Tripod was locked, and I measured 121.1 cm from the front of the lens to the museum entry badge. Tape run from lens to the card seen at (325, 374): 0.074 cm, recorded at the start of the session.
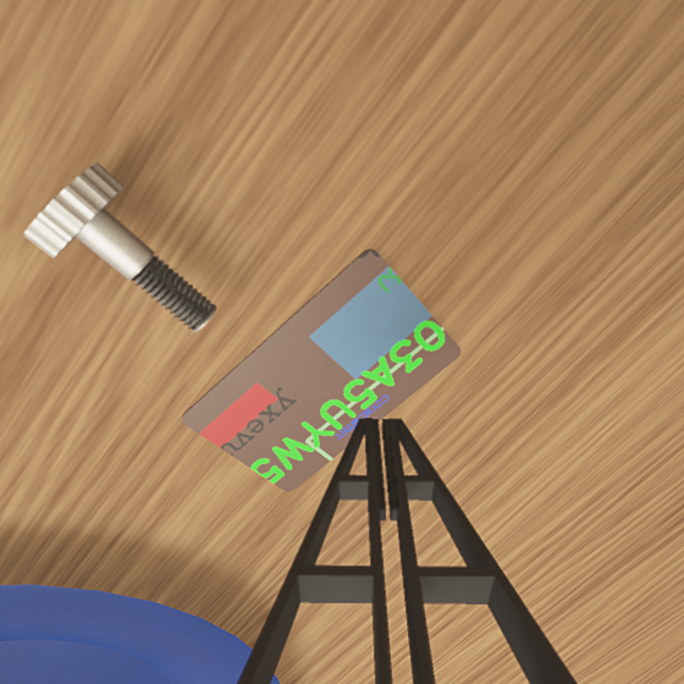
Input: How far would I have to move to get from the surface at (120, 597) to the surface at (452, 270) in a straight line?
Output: around 16.5 cm
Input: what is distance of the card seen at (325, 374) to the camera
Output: 0.074 cm can't be right. It looks like about 16.1 cm.
